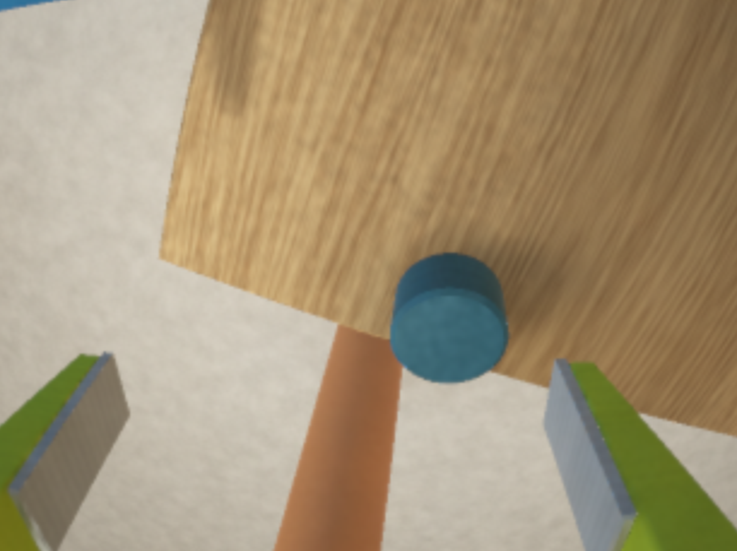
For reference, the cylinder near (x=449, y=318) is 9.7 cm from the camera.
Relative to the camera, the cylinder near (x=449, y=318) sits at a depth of 9.7 cm.
